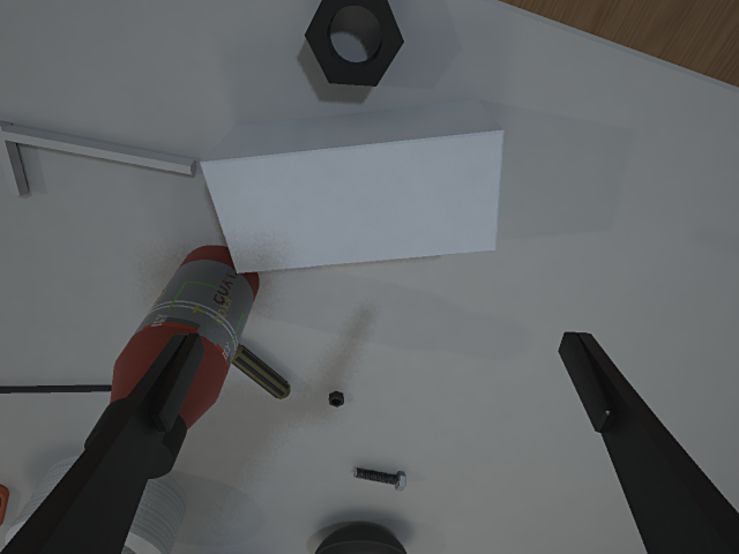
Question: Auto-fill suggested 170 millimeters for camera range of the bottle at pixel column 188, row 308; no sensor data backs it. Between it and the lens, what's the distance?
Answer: The depth is 186 millimeters.

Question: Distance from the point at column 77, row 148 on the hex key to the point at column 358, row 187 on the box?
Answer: Approximately 133 millimeters.

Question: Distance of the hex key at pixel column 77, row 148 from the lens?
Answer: Its depth is about 195 millimeters.

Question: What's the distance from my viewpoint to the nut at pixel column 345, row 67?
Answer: It's 166 millimeters away.

